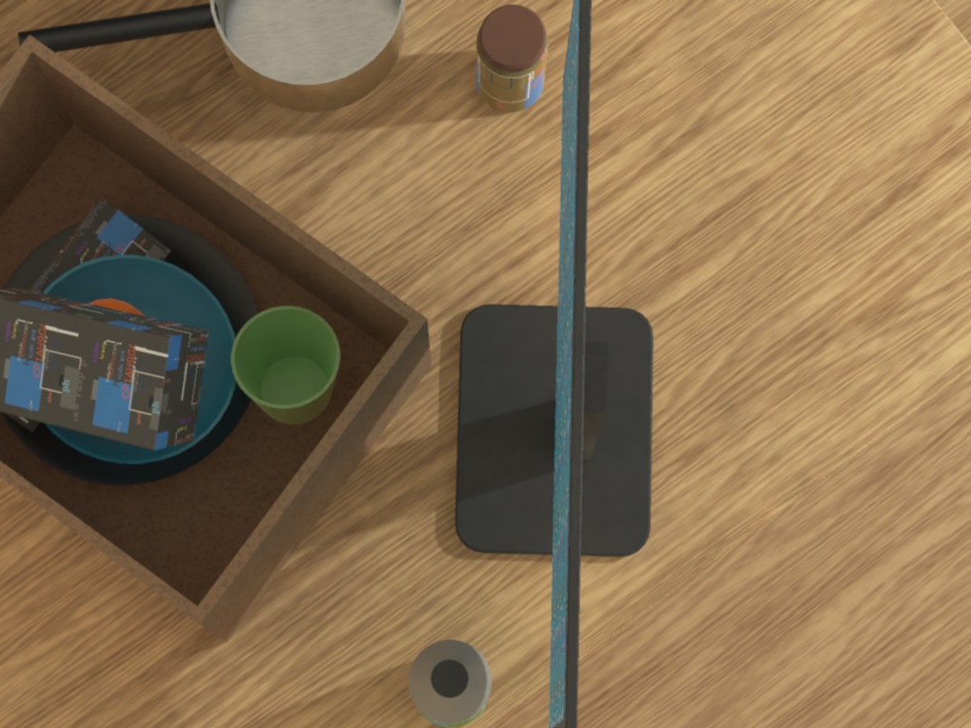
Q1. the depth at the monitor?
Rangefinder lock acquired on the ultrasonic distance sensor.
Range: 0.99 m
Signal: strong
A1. 2.17 m

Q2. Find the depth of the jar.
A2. 2.1 m

